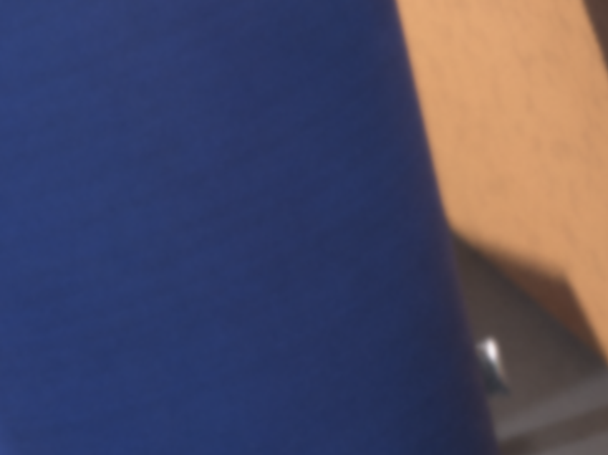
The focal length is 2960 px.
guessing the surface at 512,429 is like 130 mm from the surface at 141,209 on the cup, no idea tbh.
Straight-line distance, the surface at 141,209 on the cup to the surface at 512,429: 113 mm.
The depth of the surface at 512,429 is 385 mm.
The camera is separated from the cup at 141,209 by 285 mm.
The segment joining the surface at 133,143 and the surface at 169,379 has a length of 25 mm.
